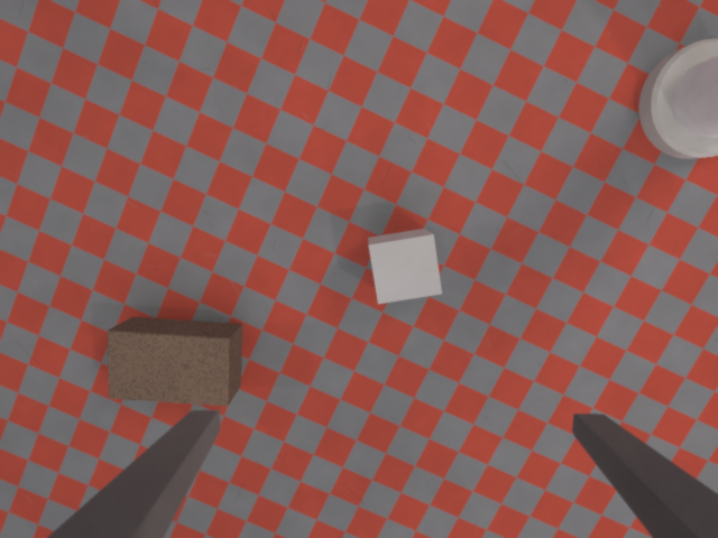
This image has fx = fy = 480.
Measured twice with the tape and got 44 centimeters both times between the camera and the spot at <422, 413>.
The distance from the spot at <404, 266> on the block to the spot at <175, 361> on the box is 20 centimeters.
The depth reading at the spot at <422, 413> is 44 centimeters.
